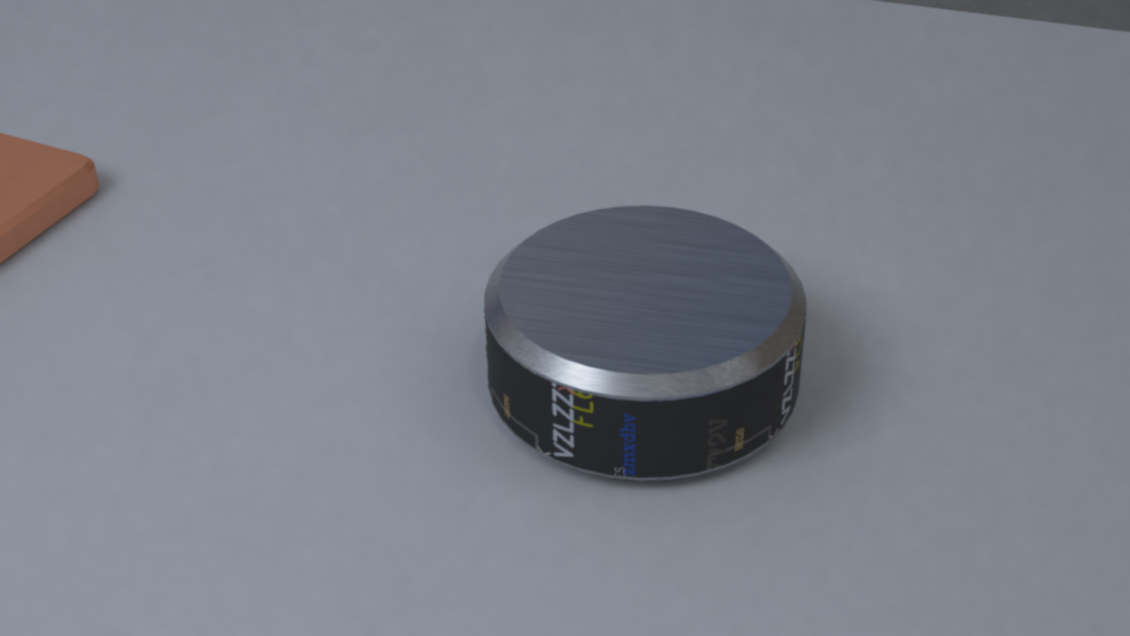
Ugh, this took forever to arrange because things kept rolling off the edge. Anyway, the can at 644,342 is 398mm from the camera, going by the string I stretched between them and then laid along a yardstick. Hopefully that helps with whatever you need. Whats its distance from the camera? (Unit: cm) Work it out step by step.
Depth ≈ 39.8 cm, as given
So the depth is 39.8 cm.
